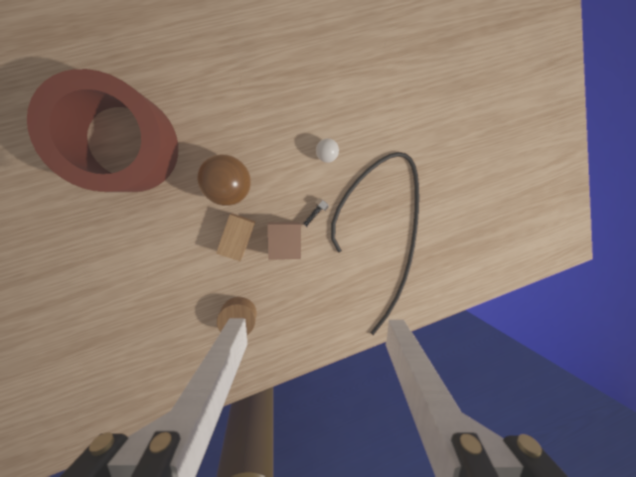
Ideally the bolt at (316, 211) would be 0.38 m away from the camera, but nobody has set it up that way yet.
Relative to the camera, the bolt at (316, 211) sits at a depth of 0.321 m.
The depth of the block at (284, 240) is 0.302 m.
